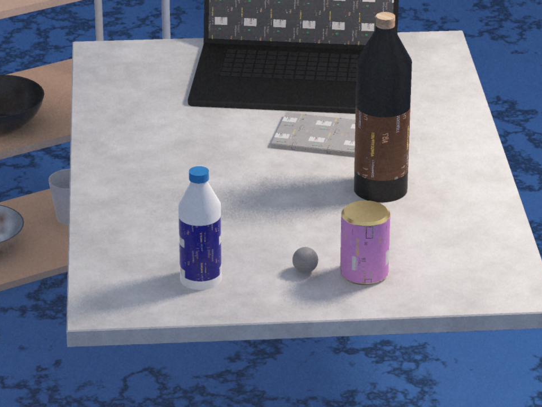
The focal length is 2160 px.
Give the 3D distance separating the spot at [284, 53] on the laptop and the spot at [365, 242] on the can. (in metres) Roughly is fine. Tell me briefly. Somewhere around 0.8 meters.
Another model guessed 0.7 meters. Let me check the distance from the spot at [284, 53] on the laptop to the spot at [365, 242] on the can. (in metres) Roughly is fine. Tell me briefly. Straight line: 0.8 meters.
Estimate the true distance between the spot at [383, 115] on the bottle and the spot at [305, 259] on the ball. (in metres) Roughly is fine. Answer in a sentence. They're about 0.3 meters apart.
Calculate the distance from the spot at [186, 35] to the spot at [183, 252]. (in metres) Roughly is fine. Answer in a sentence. It's about 2.3 meters.
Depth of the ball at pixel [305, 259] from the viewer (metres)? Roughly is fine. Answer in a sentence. It's about 3.3 meters away.
